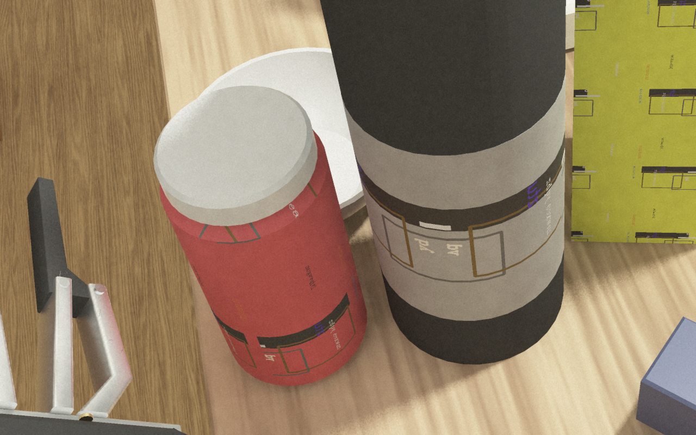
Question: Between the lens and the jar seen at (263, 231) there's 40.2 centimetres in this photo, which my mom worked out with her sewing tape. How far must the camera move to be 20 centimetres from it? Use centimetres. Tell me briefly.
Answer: That would be 20.2 centimetres.

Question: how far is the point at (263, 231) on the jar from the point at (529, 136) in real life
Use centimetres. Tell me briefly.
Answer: I get 10.4 centimetres.

